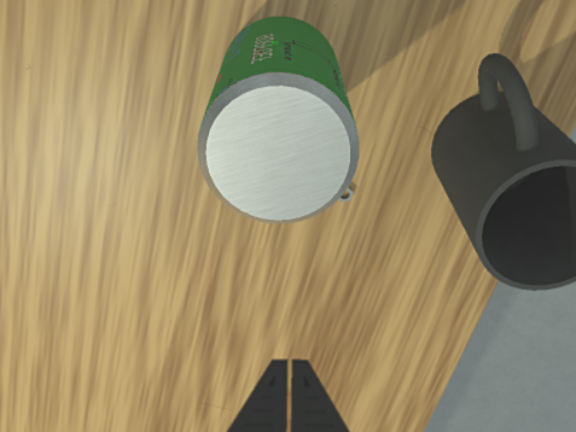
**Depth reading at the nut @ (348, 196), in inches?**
15.5

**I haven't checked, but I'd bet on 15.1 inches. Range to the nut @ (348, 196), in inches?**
15.5

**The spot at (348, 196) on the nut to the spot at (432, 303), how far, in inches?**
4.2

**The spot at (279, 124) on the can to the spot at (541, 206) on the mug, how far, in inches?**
7.4

